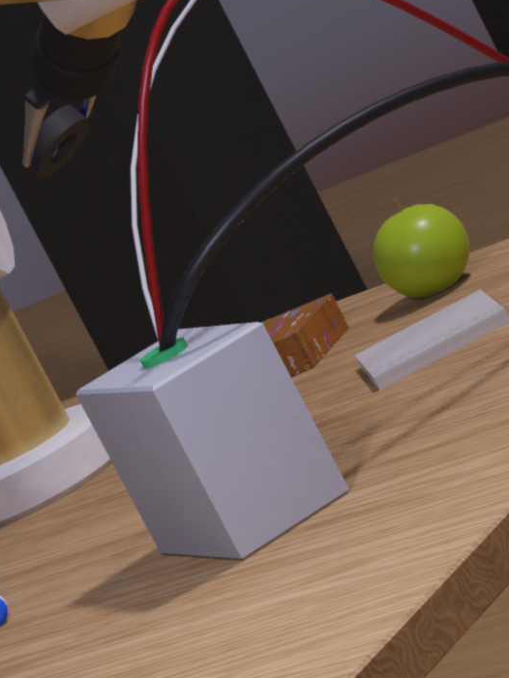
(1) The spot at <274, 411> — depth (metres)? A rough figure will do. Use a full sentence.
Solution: The camera is separated from the spot at <274, 411> by 1.8m.
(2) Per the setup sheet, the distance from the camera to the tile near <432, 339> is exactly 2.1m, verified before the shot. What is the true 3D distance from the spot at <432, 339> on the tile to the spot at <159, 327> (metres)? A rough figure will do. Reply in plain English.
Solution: Straight-line distance, the spot at <432, 339> on the tile to the spot at <159, 327>: 0.3m.
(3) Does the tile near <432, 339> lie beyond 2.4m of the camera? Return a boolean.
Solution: false
